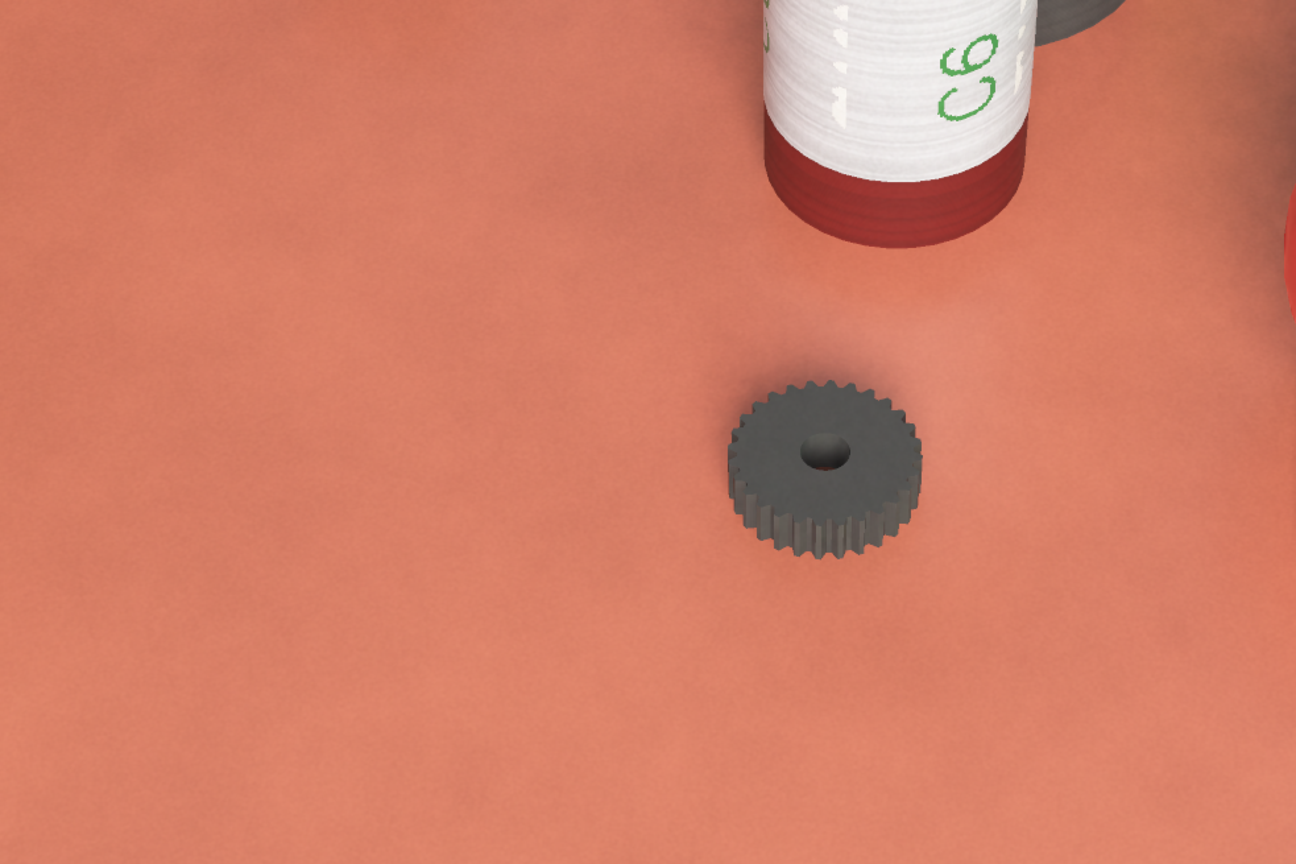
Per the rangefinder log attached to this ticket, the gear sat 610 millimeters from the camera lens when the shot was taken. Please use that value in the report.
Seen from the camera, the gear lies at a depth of 610 millimeters.
